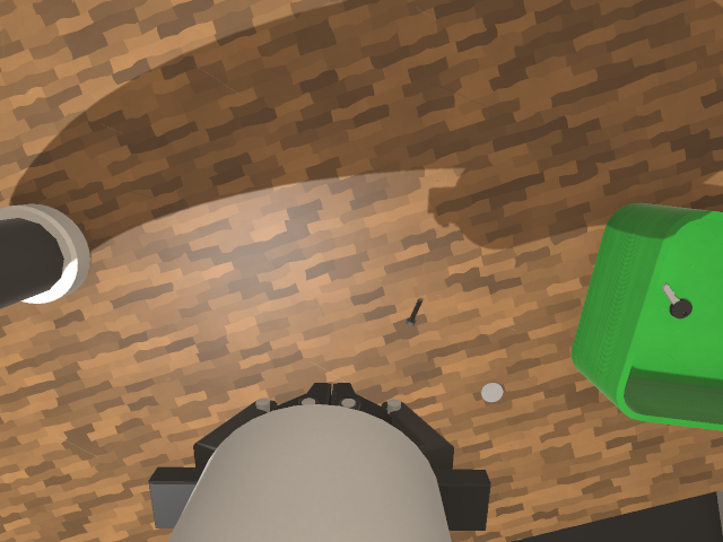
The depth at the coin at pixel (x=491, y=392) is 16 in.
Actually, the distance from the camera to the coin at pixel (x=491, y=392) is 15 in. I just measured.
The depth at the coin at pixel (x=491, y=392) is 15 in.
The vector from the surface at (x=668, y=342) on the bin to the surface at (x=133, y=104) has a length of 20 in.
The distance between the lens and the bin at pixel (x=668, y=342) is 14 in.
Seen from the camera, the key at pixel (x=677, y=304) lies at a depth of 14 in.
